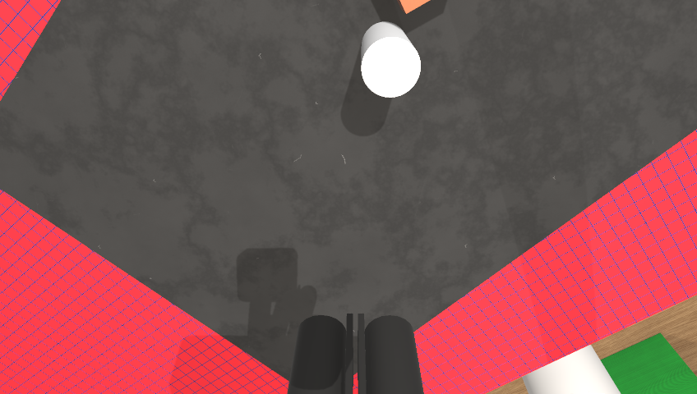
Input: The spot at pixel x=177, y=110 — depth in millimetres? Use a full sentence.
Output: The spot at pixel x=177, y=110 has a depth from the camera of 349 mm.
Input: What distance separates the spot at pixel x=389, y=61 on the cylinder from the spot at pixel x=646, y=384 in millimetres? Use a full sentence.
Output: In the real scene, the spot at pixel x=389, y=61 on the cylinder and the spot at pixel x=646, y=384 are separated by 1588 mm, point to point.
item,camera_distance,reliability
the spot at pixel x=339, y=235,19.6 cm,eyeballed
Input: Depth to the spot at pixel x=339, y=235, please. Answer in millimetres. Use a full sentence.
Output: In camera coordinates, the spot at pixel x=339, y=235 has a depth of 397 mm.
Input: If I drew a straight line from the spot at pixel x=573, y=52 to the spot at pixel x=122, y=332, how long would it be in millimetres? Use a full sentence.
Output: The segment joining the spot at pixel x=573, y=52 and the spot at pixel x=122, y=332 has a length of 481 mm.
